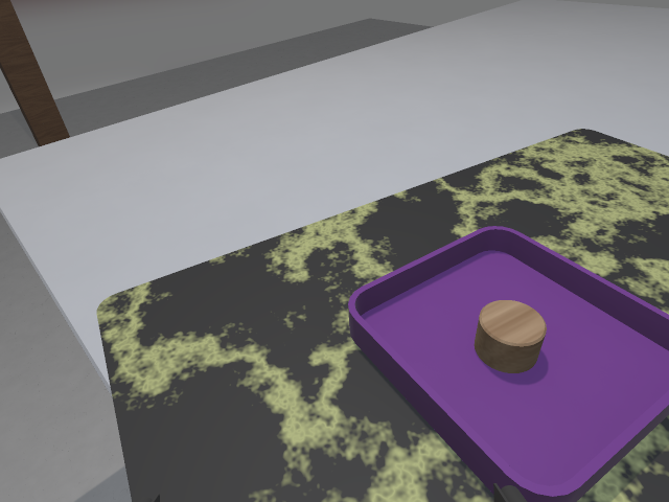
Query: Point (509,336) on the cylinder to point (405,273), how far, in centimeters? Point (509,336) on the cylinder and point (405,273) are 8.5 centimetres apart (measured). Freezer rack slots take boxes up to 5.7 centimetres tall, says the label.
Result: 8.5 centimetres
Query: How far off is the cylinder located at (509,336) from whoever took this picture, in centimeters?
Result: approximately 25.4 centimetres
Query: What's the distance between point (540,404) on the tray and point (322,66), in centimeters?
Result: approximately 72.3 centimetres
